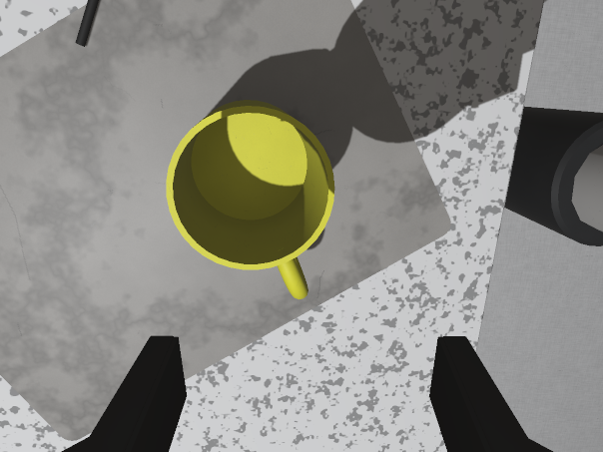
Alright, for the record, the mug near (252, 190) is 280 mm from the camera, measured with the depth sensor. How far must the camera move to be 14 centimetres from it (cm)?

It works out to 14 centimetres.

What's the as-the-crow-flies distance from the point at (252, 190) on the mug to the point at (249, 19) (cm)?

Taking depth into account, the point at (252, 190) on the mug and the point at (249, 19) are 9.7 centimetres apart.

